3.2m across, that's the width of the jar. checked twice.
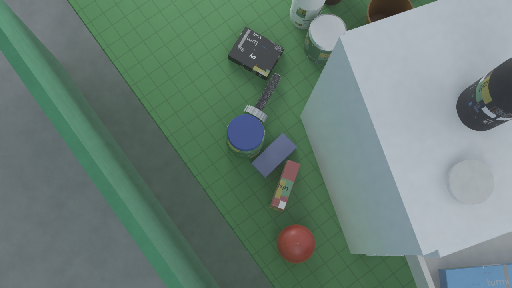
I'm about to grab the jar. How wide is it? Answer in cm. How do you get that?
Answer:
3.2m can't be right, so I'll go by the picture.
Depth: about 133.7 cm
Edge pixels: (225, 136), (264, 136)
Size in pixels = 264 - 225 = 39 px
Focal length: about 720 px
Real size = depth * size in pixels / focal length = 133.7 * 39 / 720 = 7.2 cm
